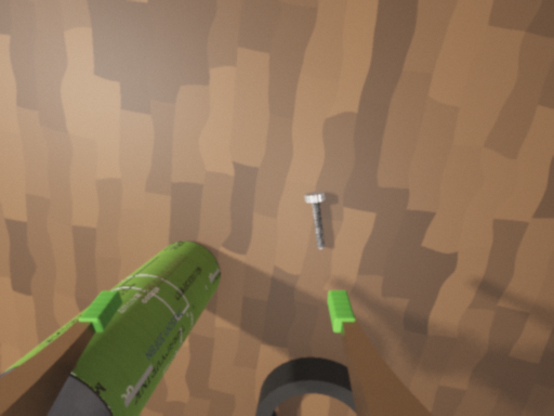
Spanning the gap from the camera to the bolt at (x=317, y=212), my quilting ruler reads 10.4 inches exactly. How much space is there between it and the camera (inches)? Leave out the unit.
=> 10.4
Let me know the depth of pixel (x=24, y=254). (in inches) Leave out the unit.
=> 12.9
